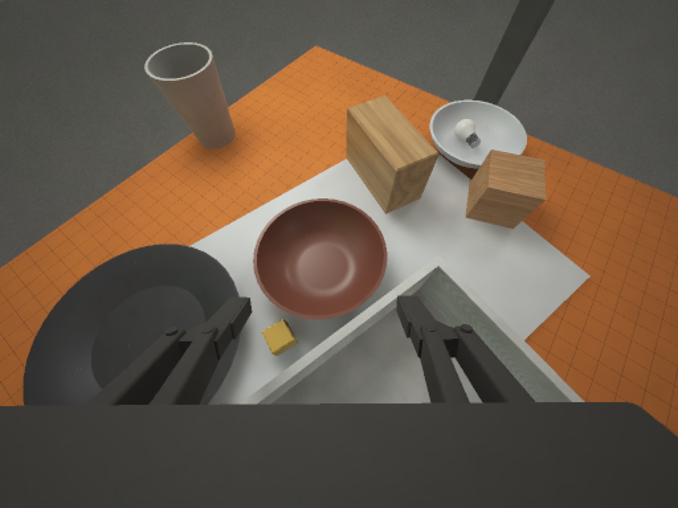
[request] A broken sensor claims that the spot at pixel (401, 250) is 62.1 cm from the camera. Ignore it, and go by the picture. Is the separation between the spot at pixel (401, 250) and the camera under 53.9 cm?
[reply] Yes.
